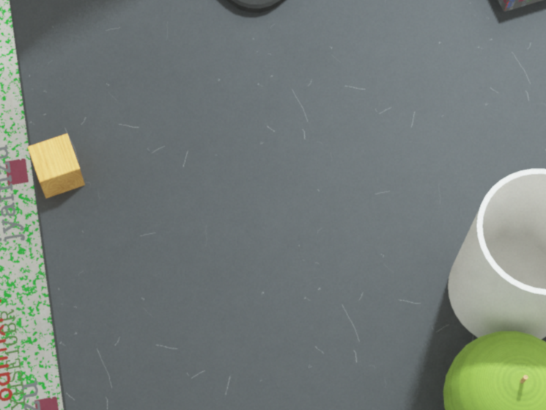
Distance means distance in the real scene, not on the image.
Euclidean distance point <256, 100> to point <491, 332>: 0.234 metres
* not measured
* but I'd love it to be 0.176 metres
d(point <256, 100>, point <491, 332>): 0.234 metres
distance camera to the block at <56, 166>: 0.798 metres
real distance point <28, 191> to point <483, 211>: 0.998 metres
